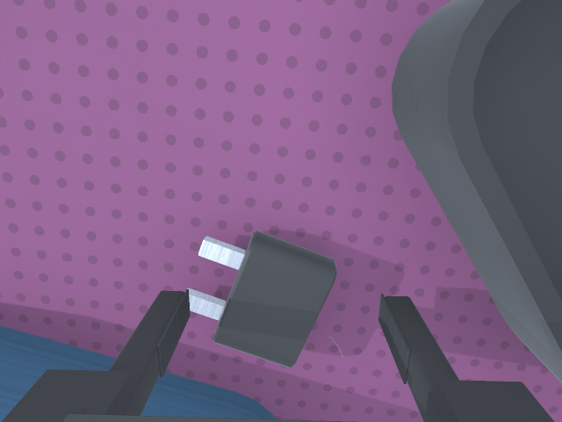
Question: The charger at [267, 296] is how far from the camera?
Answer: 130 mm.

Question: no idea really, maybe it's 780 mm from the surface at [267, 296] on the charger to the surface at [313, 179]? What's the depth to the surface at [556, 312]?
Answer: 96 mm.

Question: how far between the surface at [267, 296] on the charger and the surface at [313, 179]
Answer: 43 mm.

